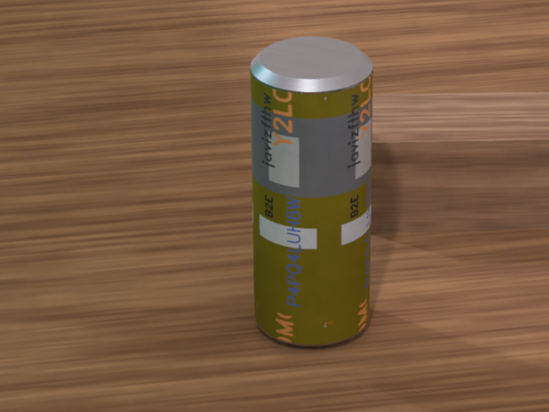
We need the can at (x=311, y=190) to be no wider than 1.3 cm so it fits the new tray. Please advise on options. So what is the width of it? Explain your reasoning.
Distance from the camera ~ 88.8 cm
Edge pixels: (252, 192), (370, 192)
Apparent size = 370 - 252 = 118 px
Focal length ~ 2020 px
Real size = distance from the camera * apparent size / focal length = 88.8 * 118 / 2020 = 5.2 cm
